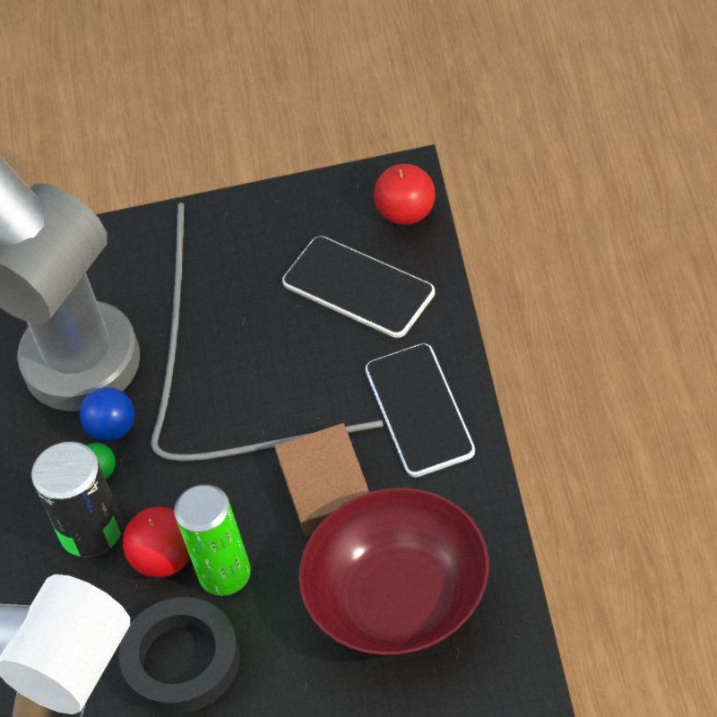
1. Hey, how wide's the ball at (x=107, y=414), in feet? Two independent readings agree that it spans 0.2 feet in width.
0.2 feet wide.
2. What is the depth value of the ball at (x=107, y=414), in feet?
It's 8.6 feet away.
